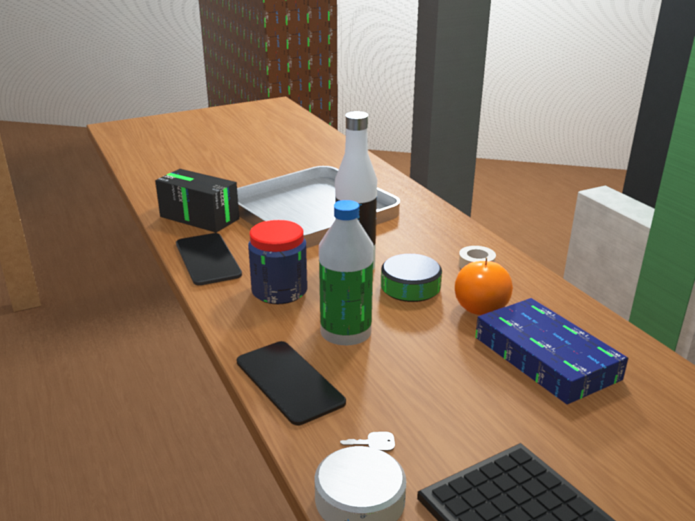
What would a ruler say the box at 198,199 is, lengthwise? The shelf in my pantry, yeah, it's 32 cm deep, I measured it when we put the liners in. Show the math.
Depth ≈ 124.3 cm
Endpoints: (157, 190), (238, 210)
Apparent span = √((238 − 157)² + (210 − 190)²) = 83 px
Focal length ≈ 730 px
Physical span = depth × apparent span ÷ focal length = 124.3 × 83 ÷ 730 = 14.1 cm
